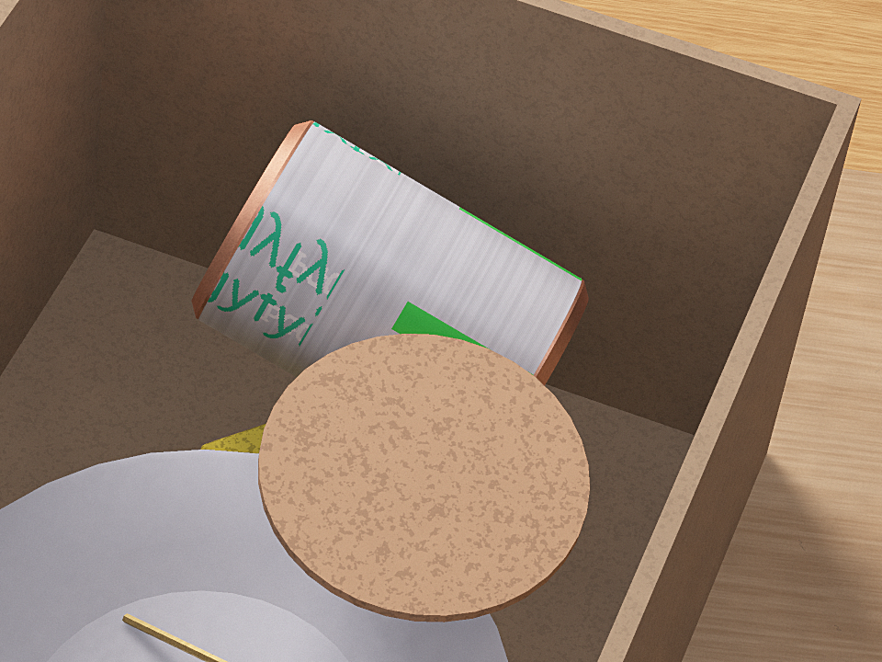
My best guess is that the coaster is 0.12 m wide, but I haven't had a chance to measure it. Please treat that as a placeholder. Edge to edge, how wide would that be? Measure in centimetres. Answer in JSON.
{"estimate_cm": 10.1}
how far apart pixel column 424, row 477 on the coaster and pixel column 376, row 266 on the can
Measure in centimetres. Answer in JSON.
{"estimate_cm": 7.4}
